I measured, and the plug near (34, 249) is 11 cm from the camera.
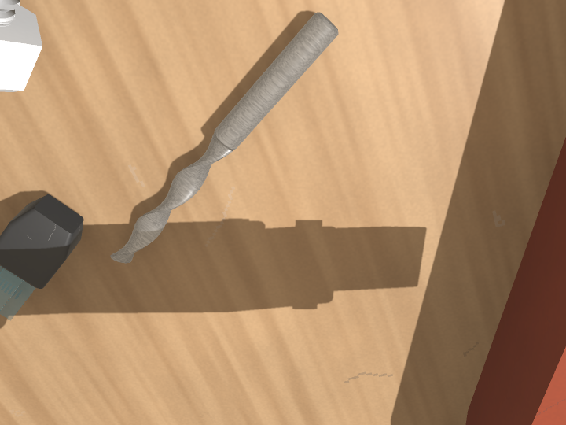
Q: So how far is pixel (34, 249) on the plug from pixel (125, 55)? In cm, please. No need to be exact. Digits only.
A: 4
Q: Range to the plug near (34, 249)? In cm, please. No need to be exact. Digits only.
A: 11
